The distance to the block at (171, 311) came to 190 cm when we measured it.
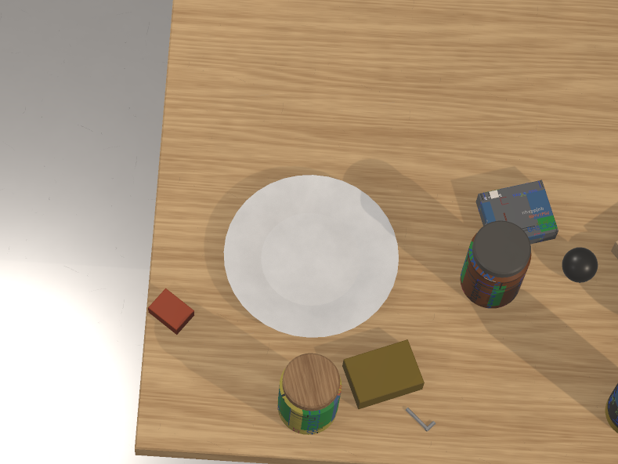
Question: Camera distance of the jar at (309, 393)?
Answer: Approximately 180 cm.

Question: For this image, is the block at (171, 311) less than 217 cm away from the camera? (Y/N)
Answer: Y.

